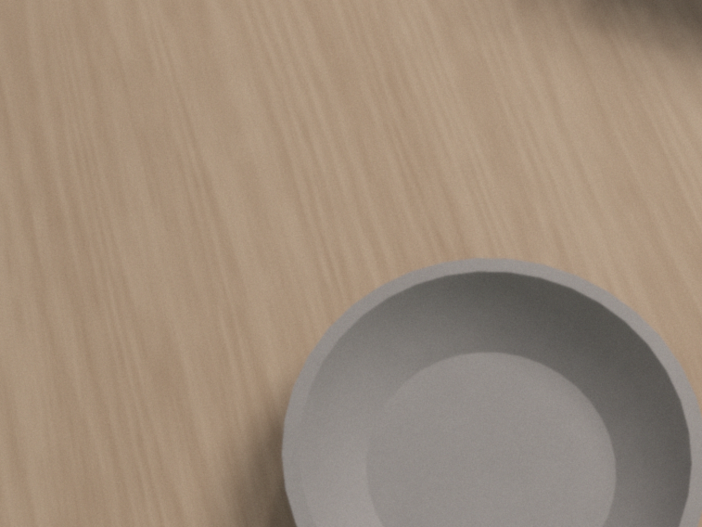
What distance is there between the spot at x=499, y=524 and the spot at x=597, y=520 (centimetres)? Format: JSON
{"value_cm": 1.8}
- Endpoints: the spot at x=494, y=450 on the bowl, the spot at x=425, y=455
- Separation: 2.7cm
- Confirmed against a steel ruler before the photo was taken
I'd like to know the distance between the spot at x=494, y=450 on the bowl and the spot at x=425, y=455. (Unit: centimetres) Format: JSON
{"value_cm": 2.7}
